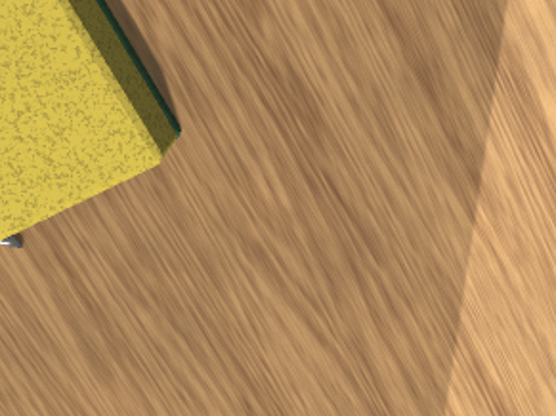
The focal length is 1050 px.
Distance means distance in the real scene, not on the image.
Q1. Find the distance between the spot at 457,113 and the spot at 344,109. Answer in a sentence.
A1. The spot at 457,113 and the spot at 344,109 are 37 millimeters apart.

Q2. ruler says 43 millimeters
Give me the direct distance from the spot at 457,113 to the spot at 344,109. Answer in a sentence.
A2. The straight-line distance between the spot at 457,113 and the spot at 344,109 is 43 millimeters.

